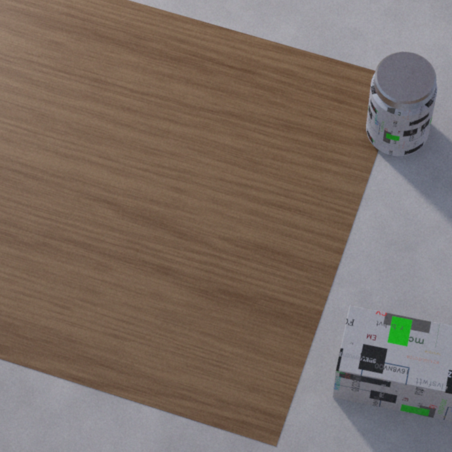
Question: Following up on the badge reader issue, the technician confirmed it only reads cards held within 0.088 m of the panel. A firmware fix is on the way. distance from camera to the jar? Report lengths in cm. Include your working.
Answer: Physical size ≈ 6.3 cm
Edges: (369, 98), (433, 109)
Size in the image = √((433 − 369)² + (109 − 98)²) = 65 px
Focal length ≈ 1420 px
Depth = focal length × physical size ÷ size in the image = 1420 × 6.3 ÷ 65 = 137.6 cm
